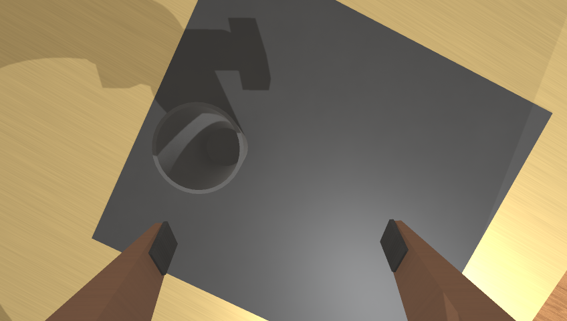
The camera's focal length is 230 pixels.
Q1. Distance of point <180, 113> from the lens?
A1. 17.7 cm

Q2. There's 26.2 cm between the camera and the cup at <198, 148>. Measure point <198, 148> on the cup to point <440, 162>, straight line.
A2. 29 cm

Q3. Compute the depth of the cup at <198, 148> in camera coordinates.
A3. 26.2 cm

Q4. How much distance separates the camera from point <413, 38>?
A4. 27.8 cm

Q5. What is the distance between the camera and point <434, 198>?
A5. 29.1 cm

